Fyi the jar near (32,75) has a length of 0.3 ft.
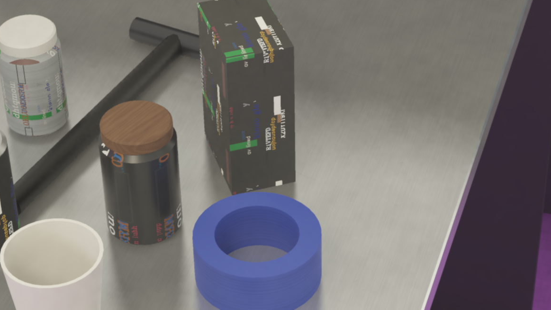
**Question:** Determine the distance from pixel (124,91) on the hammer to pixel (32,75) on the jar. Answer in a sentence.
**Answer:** It comes to 0.3 ft.

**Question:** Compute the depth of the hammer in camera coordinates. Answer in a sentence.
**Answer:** The depth is 4 ft.

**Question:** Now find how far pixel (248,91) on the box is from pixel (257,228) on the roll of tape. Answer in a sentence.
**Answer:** I get 0.3 ft.

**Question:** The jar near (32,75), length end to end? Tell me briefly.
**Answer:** 0.3 ft, going by the figure you gave.

